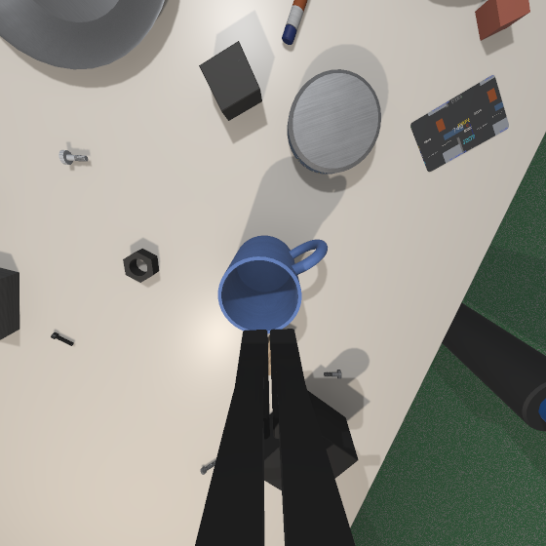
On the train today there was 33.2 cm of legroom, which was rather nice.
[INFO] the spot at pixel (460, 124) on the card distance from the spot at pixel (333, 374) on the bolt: 31.7 cm
